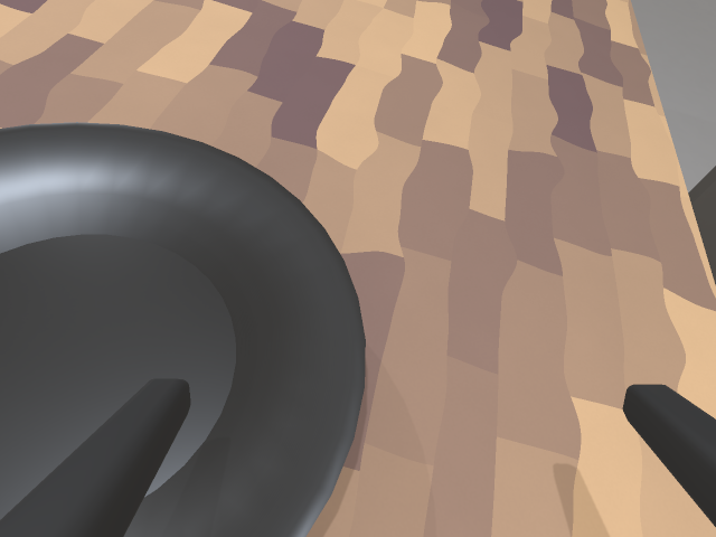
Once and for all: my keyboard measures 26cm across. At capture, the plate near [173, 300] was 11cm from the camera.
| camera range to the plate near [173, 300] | 11cm |
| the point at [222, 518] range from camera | 8.1cm |
